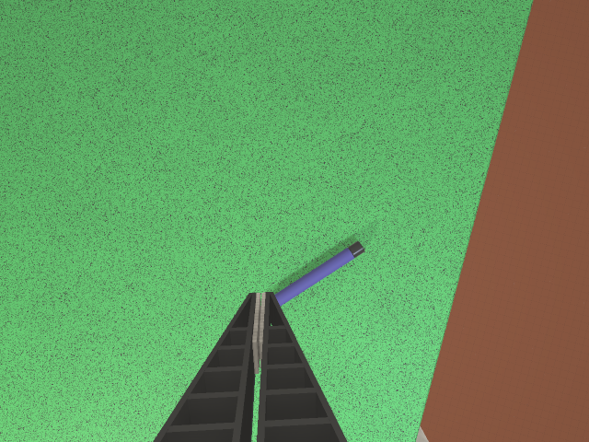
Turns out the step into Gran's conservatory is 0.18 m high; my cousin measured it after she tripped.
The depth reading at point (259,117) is 0.45 m.
